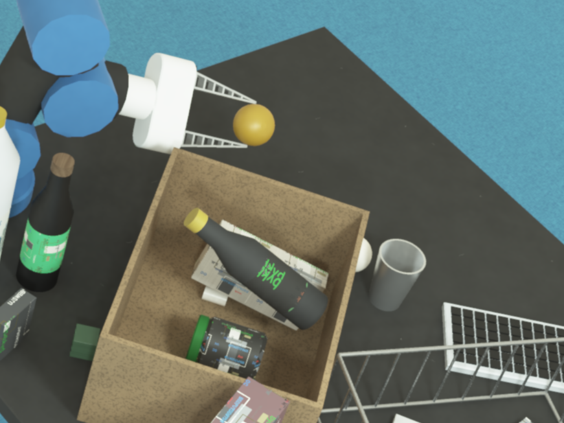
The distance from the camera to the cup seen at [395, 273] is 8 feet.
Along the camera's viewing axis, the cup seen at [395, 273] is 8 feet out.
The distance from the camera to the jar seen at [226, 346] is 7 feet.
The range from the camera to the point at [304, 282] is 7 feet.
